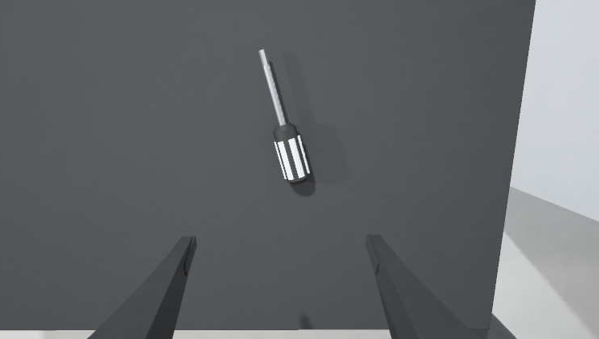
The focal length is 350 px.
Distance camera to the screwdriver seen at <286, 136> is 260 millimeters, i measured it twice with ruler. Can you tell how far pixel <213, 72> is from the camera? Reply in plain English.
The depth of pixel <213, 72> is 266 millimeters.
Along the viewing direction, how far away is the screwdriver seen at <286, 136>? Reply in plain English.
The screwdriver seen at <286, 136> is at a depth of 260 millimeters.
